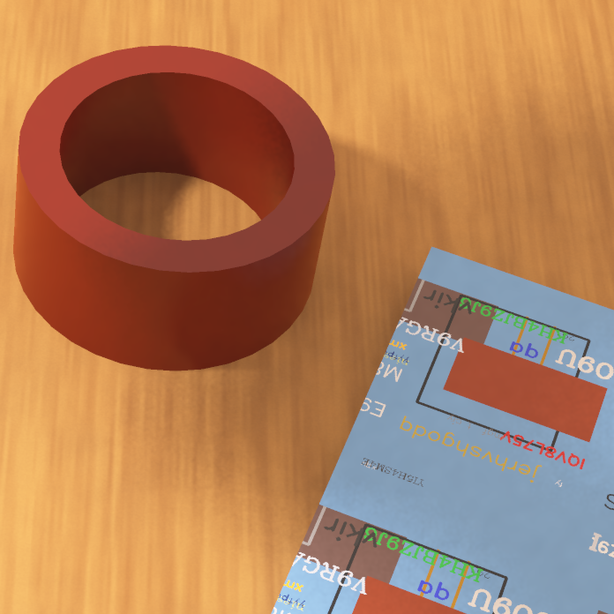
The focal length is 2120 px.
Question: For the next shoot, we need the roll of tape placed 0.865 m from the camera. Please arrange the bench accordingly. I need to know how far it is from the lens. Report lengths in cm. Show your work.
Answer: Actual size ≈ 9.9 cm
Edges: (17, 177), (321, 238)
Size in pixels = √((321 - 17)² + (238 - 177)²) = 310 px
Distance from the camera = focal length × actual size / size in pixels = 2120 × 9.9 / 310 = 67.7 cm
